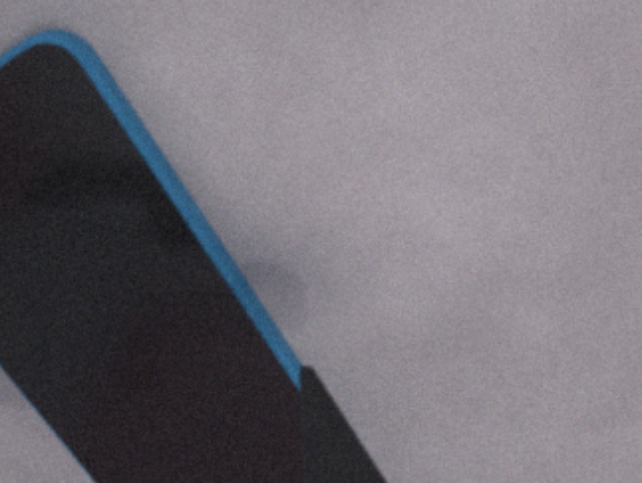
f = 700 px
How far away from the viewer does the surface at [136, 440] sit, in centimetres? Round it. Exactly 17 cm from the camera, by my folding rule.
17 cm
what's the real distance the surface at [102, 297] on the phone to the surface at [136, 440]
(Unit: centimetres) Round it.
about 4 cm
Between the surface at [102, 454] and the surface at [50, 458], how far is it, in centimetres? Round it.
about 2 cm
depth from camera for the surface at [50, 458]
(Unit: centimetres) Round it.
about 18 cm
